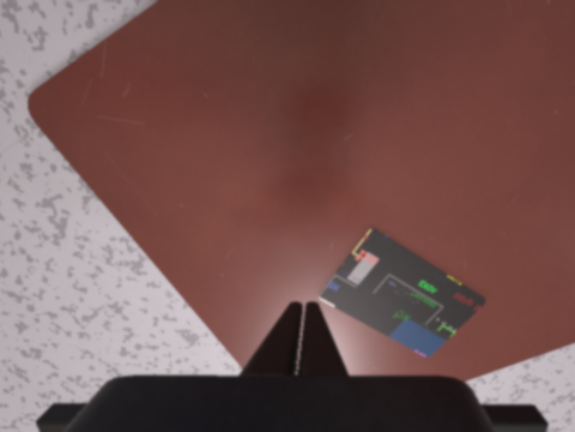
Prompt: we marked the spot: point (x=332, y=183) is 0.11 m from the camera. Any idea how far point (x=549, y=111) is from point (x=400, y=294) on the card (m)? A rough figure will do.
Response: 0.09 m

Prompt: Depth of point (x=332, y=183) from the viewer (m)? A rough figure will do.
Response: 0.11 m

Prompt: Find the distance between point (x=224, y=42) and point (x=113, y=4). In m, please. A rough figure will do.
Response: 0.04 m

